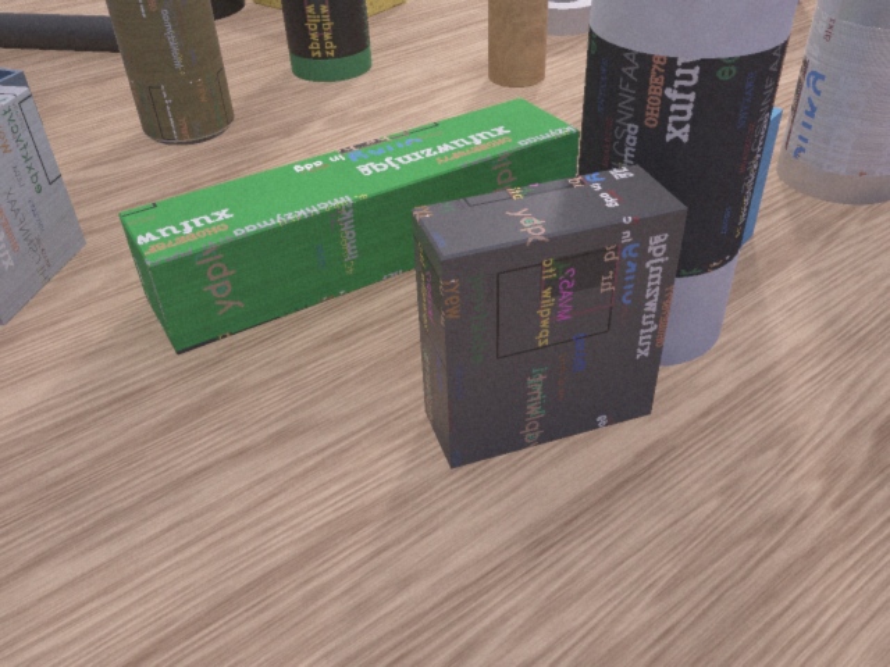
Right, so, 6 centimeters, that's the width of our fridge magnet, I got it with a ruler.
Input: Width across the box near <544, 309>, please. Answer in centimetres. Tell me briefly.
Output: Around 7.8 cm, I'd say.
